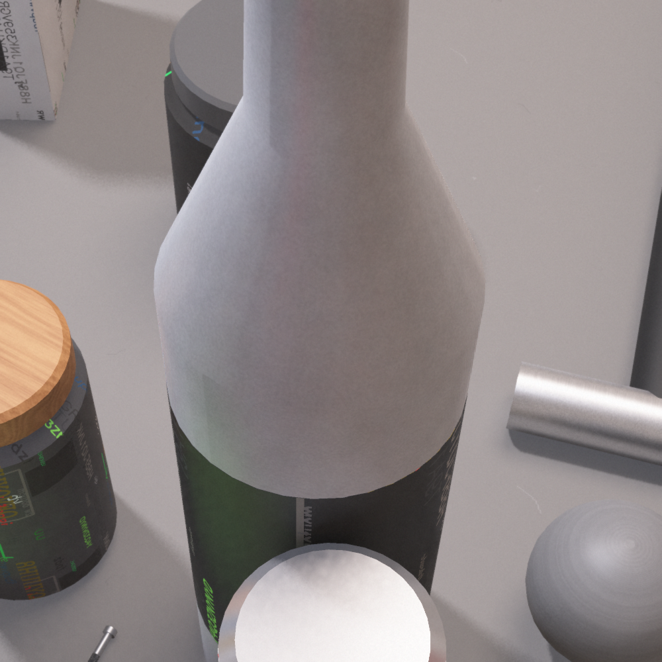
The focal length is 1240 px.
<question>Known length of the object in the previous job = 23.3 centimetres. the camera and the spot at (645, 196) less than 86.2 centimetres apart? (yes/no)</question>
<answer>Yes.</answer>
